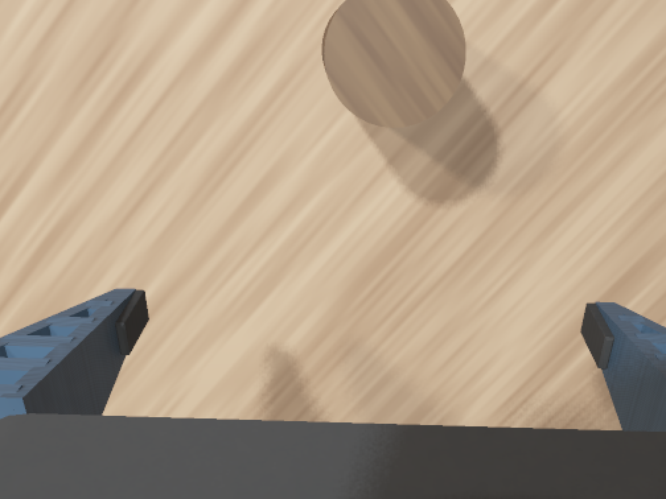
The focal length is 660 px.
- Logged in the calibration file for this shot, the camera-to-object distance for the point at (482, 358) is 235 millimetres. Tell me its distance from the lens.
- The depth is 235 millimetres.
